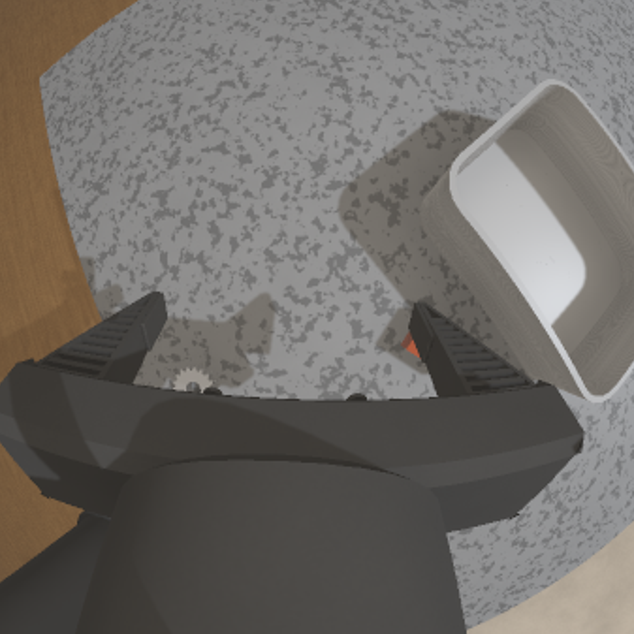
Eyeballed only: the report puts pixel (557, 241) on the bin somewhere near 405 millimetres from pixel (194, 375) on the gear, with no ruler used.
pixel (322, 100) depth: 234 millimetres
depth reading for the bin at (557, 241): 225 millimetres
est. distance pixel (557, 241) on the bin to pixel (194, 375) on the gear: 293 millimetres
